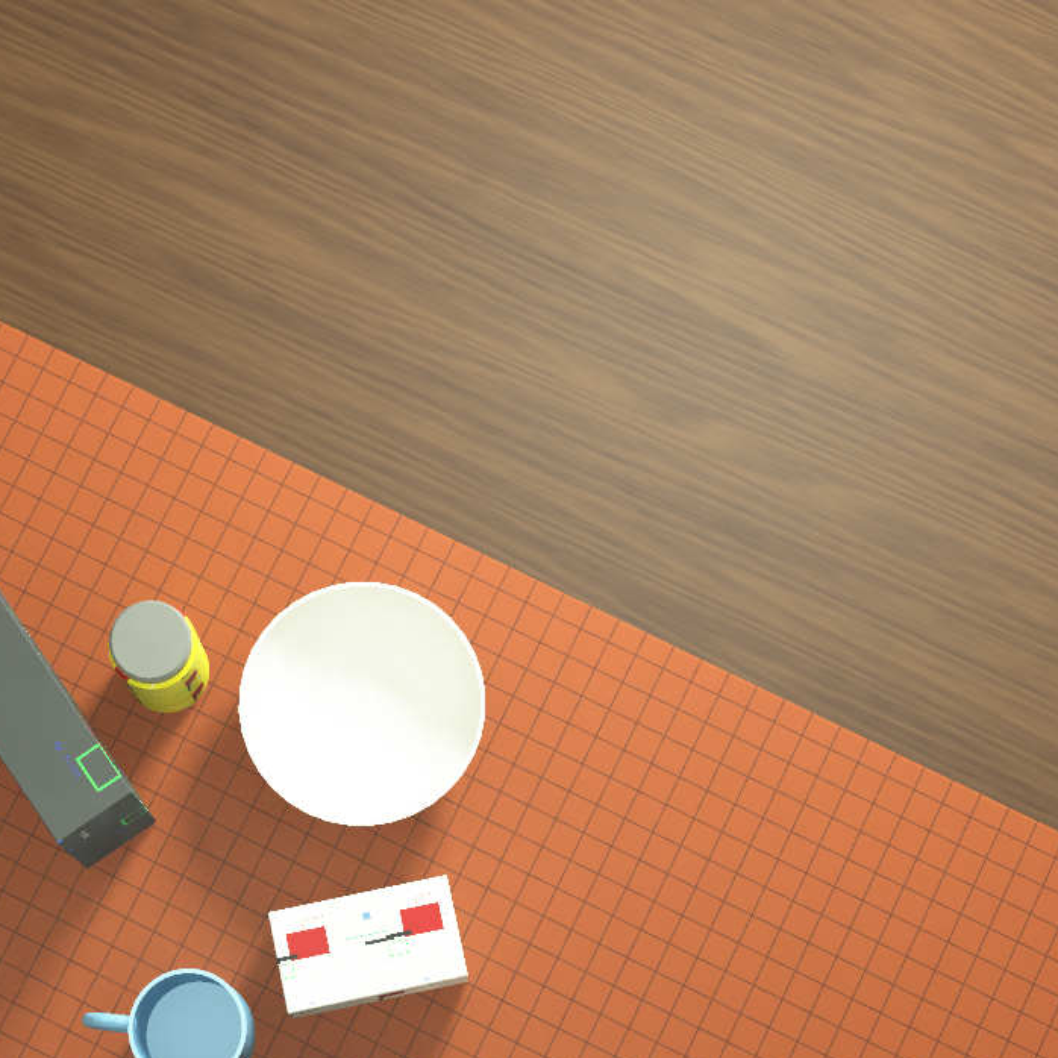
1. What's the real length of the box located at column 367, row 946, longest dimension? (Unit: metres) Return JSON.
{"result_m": 0.12}
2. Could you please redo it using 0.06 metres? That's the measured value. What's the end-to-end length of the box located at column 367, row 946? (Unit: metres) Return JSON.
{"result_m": 0.06}
